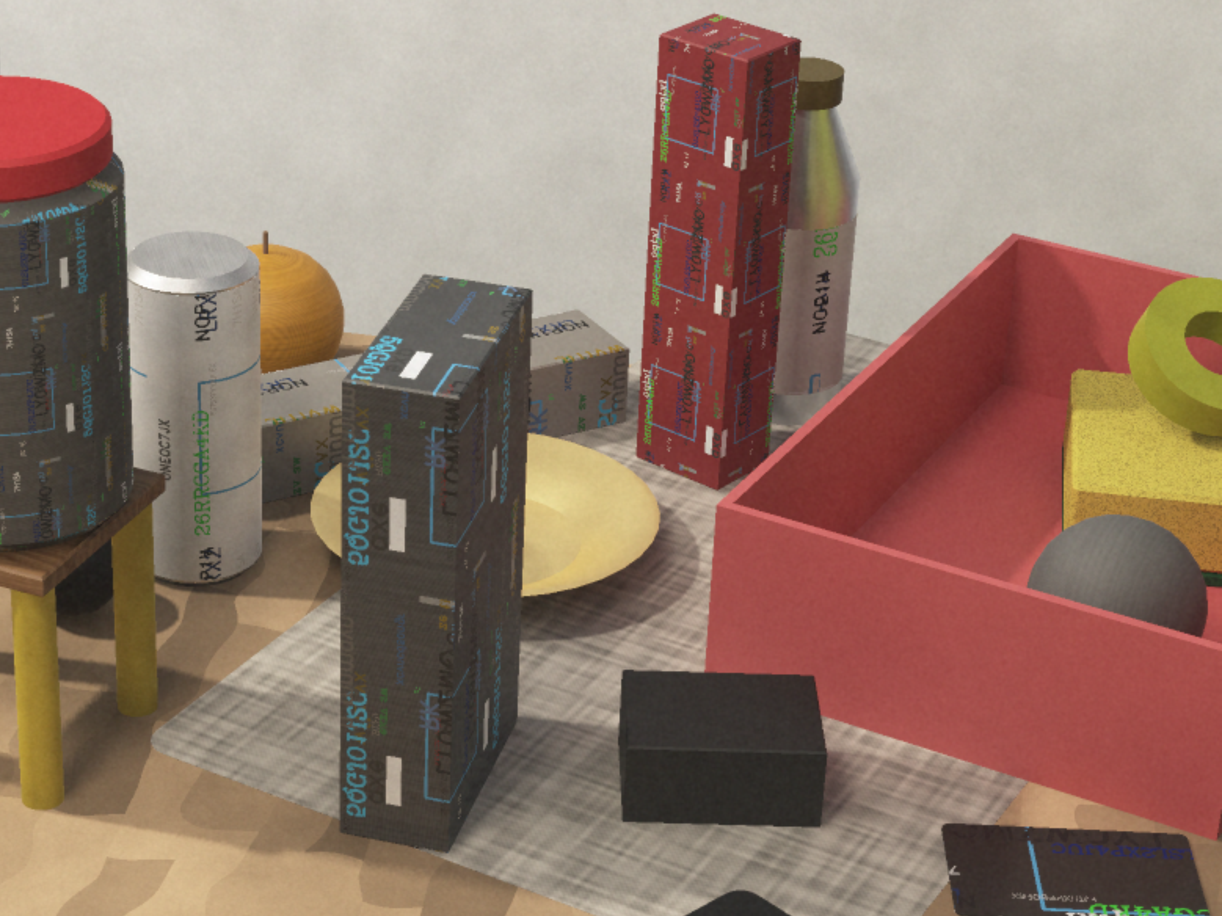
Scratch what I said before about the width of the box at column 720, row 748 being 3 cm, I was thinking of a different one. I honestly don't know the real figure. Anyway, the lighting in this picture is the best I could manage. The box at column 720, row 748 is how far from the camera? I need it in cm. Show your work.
Physical span ≈ 7.2 cm
Edges: (618, 745), (825, 751)
Span in pixels = √((825 - 618)² + (751 - 745)²) = 207 px
Focal length ≈ 3010 px
Depth = focal length × physical span / span in pixels = 3010 × 7.2 / 207 = 104.7 cm
